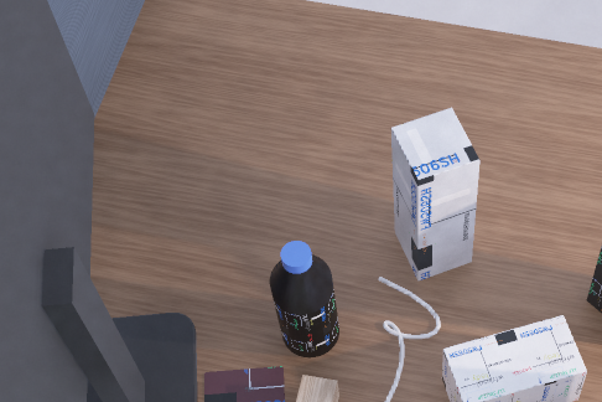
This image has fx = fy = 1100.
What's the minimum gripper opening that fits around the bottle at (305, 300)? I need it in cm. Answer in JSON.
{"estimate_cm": 6}

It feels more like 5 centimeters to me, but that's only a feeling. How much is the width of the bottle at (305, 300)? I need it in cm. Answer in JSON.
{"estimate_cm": 6}

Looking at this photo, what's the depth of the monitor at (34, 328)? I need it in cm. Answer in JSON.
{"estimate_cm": 89.3}

